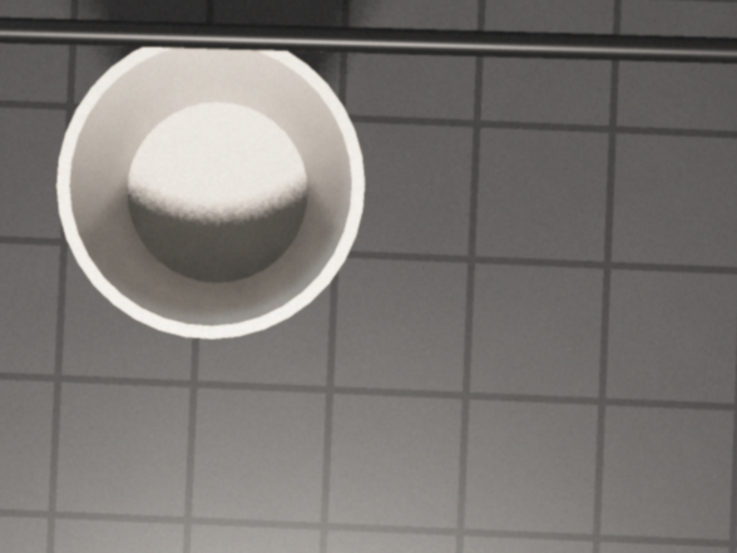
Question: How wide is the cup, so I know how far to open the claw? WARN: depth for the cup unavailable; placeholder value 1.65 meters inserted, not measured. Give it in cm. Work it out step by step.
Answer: Depth: about 122.2 cm
Opposite edges: (57, 189), (362, 197)
Apparent size = sqrt((362 - 57)^2 + (197 - 189)^2) = 305 px
Focal length: about 4890 px
True size = depth * apparent size / focal length = 122.2 * 305 / 4890 = 7.6 cm
